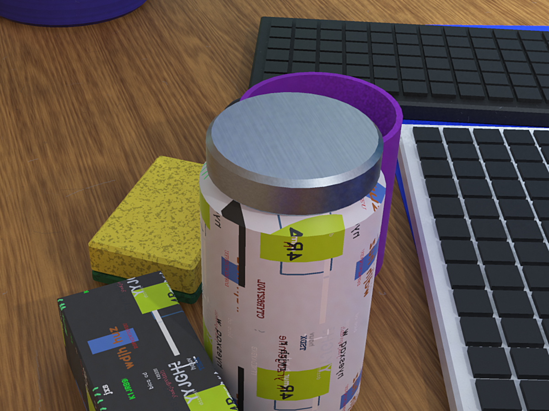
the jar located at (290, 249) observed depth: 0.285 metres
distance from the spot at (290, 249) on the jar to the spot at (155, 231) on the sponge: 0.152 metres
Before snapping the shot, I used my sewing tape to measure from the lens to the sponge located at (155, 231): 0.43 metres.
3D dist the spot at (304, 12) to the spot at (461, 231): 0.338 metres
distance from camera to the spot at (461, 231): 0.449 metres
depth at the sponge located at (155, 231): 0.43 metres
